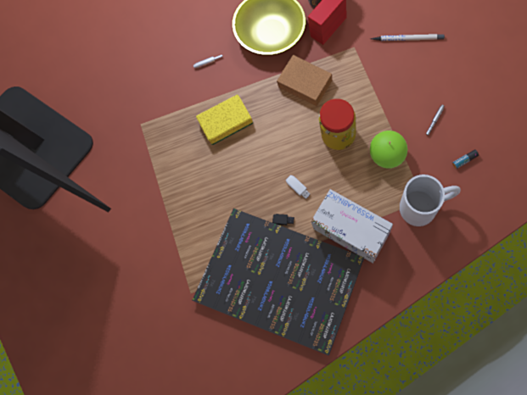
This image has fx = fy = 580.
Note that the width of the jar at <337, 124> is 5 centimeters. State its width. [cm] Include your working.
Actual span = 5.0 cm (from the question)
There's nothing to calculate: the width is 5.0 cm.
